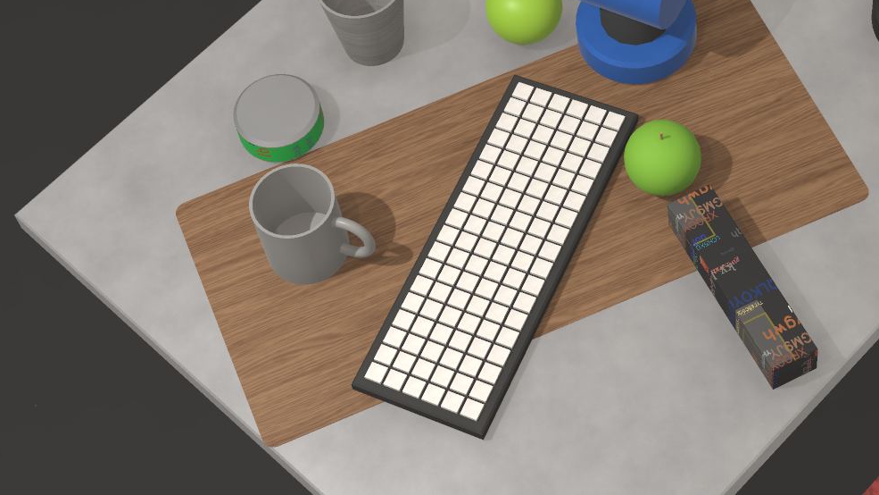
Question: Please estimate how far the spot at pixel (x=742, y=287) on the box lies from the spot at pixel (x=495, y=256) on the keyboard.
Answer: ~0.23 m.

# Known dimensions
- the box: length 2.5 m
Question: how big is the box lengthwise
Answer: That 2.5 m doesn't fit this picture. I'd estimate 0.19 m.

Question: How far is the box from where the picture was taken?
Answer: ~1.83 m.

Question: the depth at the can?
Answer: ~1.99 m.

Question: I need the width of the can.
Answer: ~0.08 m.

